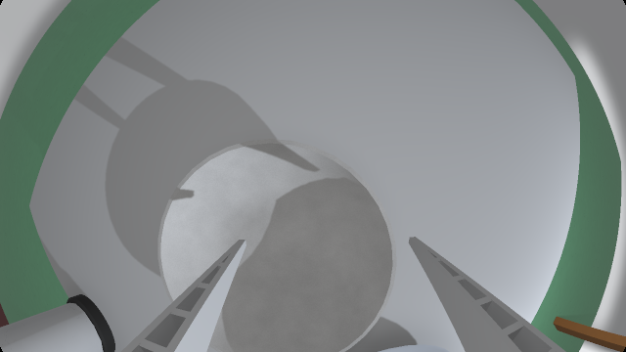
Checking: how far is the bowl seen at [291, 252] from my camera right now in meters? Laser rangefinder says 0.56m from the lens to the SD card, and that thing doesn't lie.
Roughly 0.165m
